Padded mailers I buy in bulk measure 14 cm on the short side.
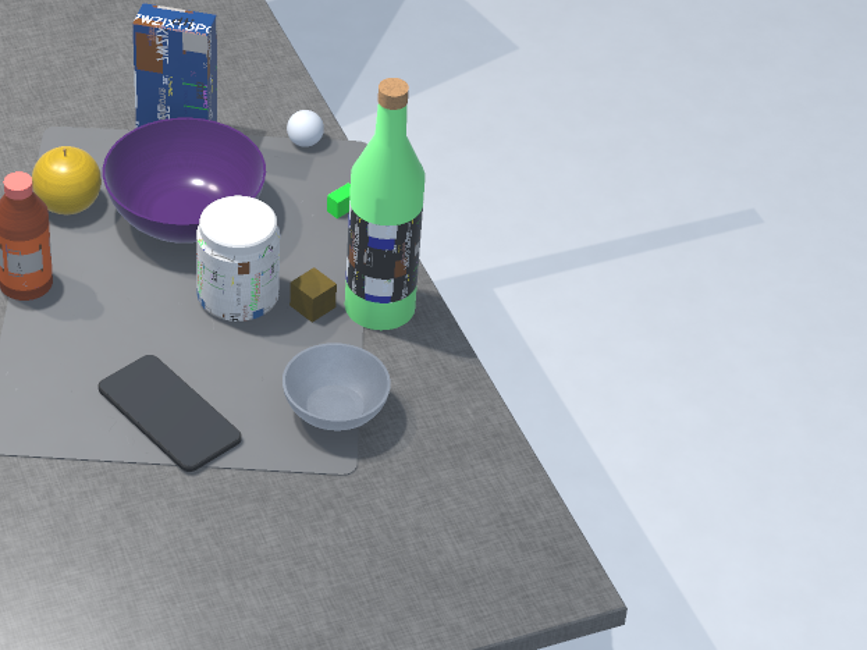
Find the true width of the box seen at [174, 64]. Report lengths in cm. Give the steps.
Distance ≈ 258.8 cm
Edges: (134, 65), (216, 65)
Apparent size = 216 - 134 = 82 px
Focal length ≈ 2310 px
Real size = distance × apparent size / focal length = 258.8 × 82 / 2310 = 9.2 cm
